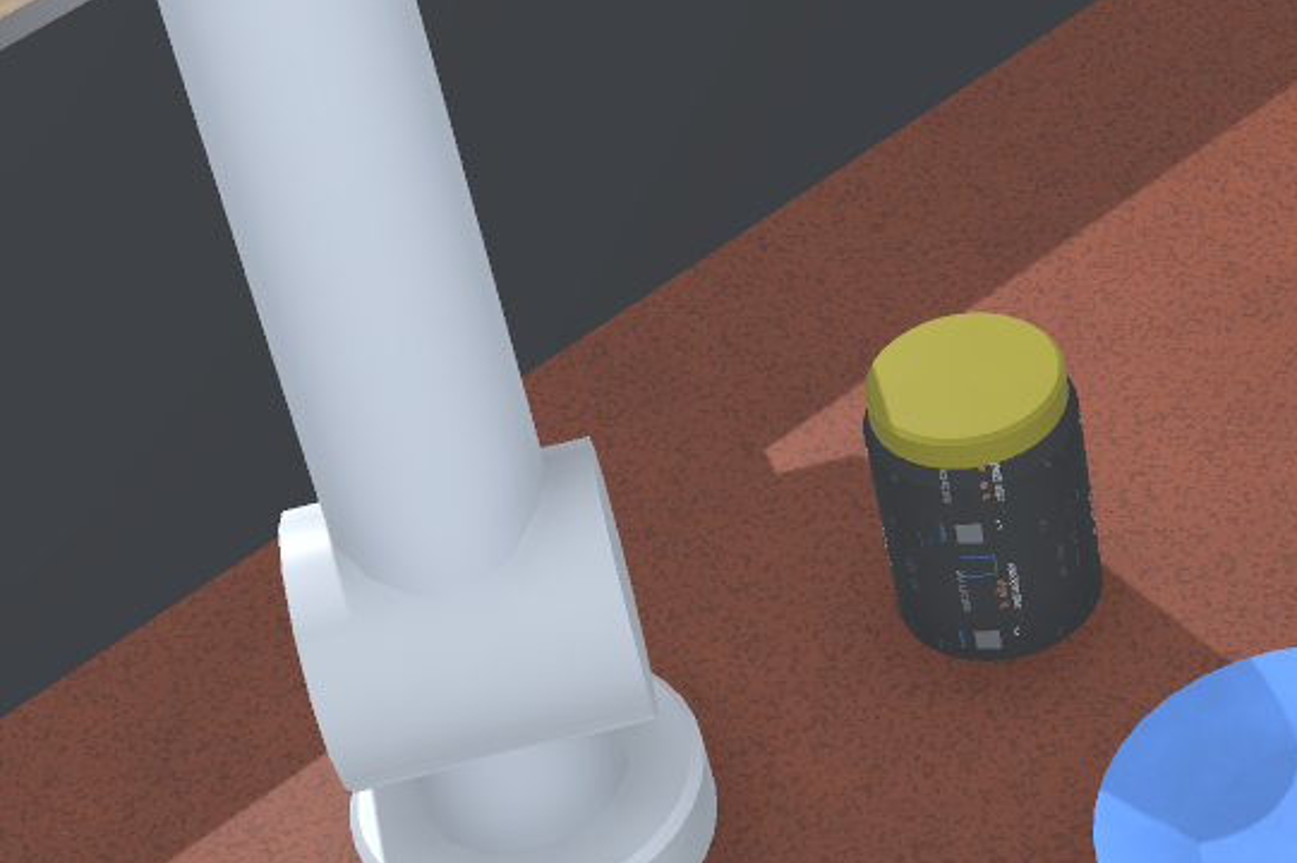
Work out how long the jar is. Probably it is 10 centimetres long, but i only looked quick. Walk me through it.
Depth ≈ 120.9 cm
Endpoints: (953, 315), (1011, 657)
Size in the image = √((1011 − 953)² + (657 − 315)²) = 347 px
Focal length ≈ 3200 px
Real size = depth × size in the image ÷ focal length = 120.9 × 347 ÷ 3200 = 13.1 cm
